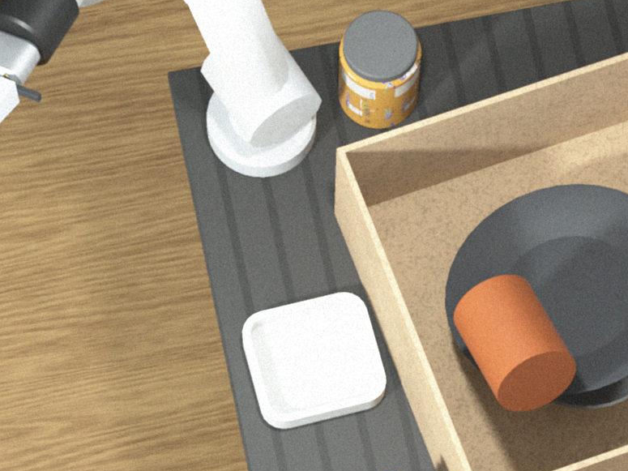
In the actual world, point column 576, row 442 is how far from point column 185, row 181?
About 0.92 m, straight-line.
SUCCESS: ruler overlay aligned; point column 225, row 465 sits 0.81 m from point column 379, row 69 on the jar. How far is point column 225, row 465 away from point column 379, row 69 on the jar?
0.81 m, going by the figure you gave.
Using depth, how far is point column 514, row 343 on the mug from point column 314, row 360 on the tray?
Straight line: 0.31 m.
